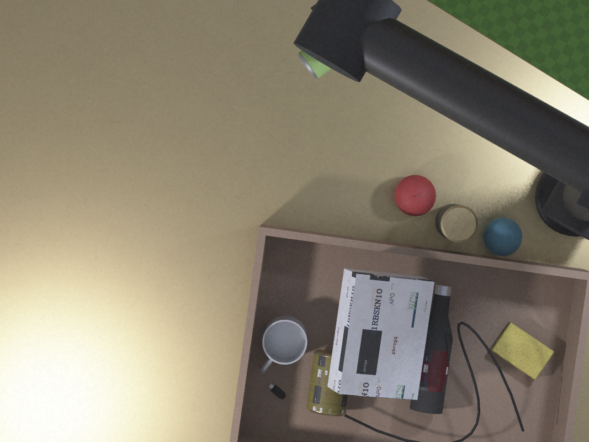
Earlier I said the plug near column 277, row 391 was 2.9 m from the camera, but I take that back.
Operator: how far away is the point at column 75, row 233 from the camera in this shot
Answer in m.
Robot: 2.76 m
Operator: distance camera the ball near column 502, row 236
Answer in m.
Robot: 2.69 m
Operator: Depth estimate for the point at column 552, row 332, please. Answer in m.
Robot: 2.76 m
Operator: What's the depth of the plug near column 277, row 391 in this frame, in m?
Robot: 2.76 m
